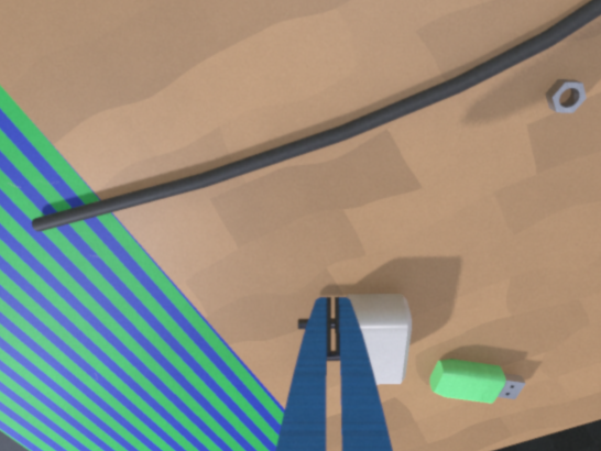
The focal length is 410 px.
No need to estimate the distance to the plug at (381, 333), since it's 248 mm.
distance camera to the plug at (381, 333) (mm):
248
